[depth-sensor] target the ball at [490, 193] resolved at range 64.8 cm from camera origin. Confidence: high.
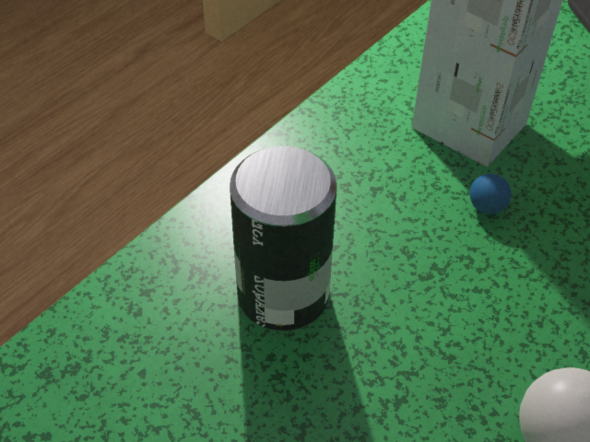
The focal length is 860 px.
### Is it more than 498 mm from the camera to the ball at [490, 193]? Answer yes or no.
Yes.

